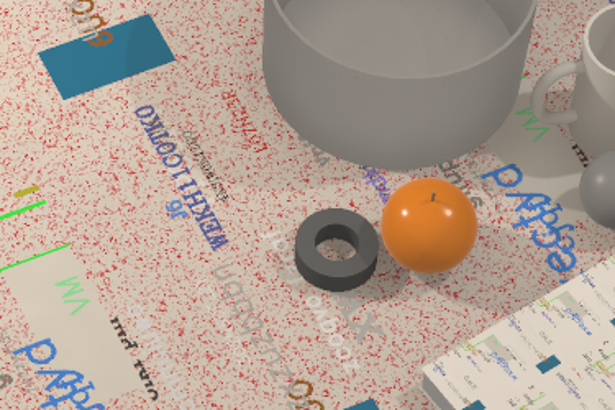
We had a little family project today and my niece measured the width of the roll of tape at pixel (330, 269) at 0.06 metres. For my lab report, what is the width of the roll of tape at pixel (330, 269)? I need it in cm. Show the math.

True span ≈ 6.0 cm (your figure)
No estimate is needed, so the answer is 6.0 cm.
